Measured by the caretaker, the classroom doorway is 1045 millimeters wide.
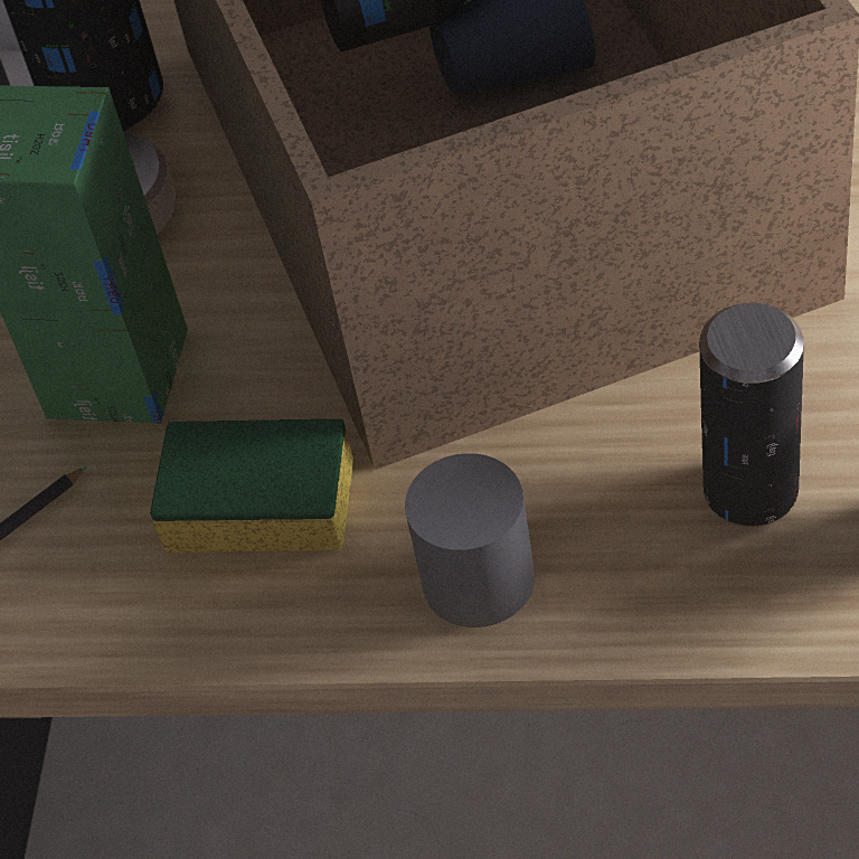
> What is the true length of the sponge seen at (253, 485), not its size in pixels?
Around 107 millimeters.
